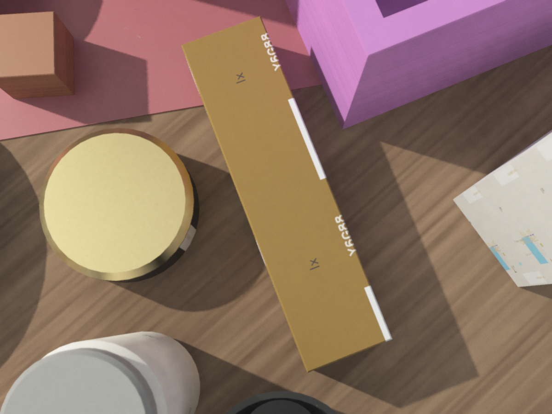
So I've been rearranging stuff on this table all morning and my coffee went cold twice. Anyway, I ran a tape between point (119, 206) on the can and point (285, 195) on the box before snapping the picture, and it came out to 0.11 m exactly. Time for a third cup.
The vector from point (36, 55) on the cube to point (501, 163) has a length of 0.336 m.
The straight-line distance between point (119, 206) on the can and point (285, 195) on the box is 0.11 m.
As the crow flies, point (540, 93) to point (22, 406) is 0.405 m.
